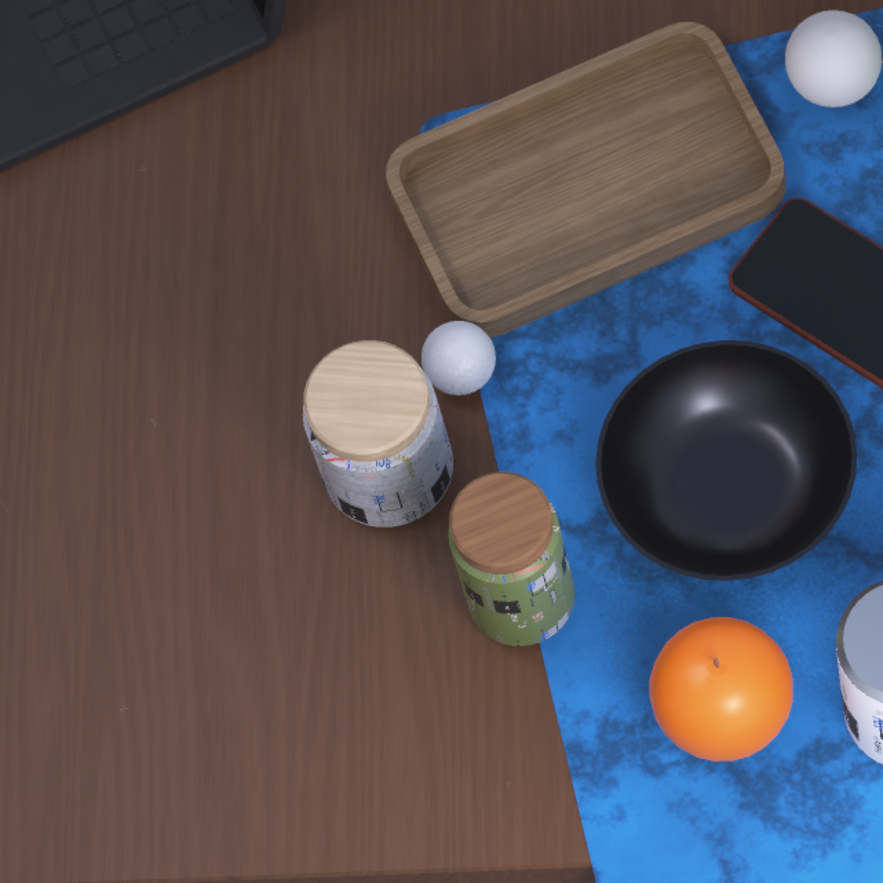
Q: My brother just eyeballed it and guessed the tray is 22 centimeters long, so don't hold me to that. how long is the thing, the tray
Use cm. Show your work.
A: Depth: about 283.1 cm
Opposite edges: (418, 253), (753, 104)
Apparent size = sqrt((753 - 418)^2 + (253 - 104)^2) = 367 px
Focal length: about 4870 px
Physical size = depth * apparent size / focal length = 283.1 * 367 / 4870 = 21.3 cm
